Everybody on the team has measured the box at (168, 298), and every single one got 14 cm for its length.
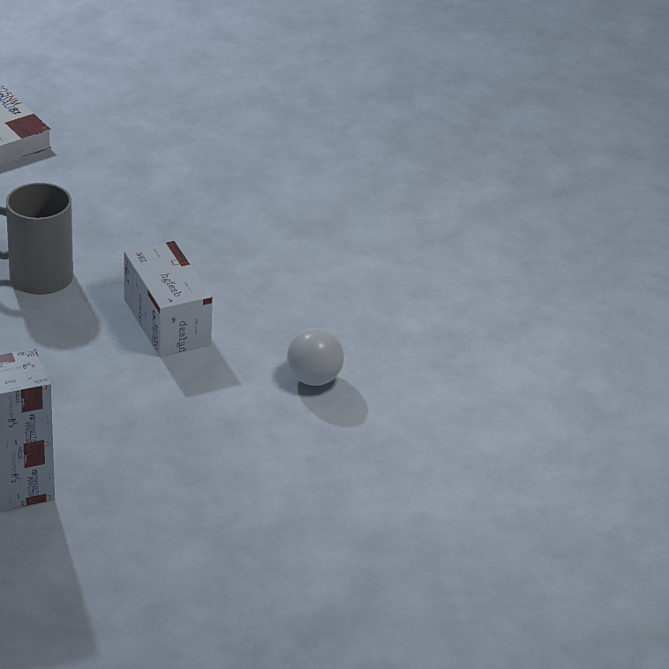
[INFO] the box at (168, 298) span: 14 cm.
